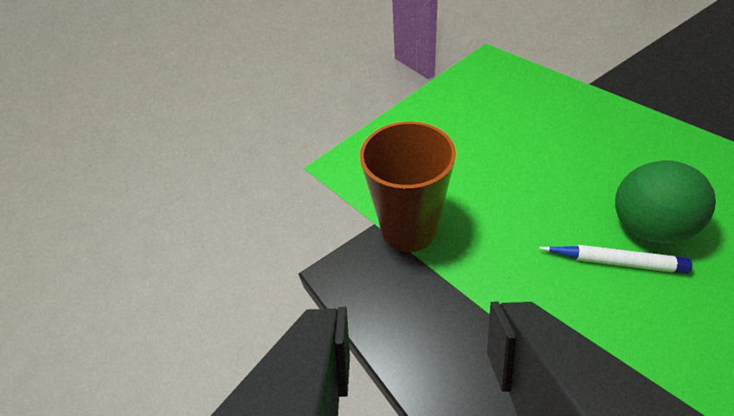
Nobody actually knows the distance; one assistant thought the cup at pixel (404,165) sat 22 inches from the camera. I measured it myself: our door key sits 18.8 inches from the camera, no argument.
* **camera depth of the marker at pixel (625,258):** 13.4 inches
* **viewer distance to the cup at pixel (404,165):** 14.5 inches
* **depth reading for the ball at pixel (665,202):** 12.5 inches
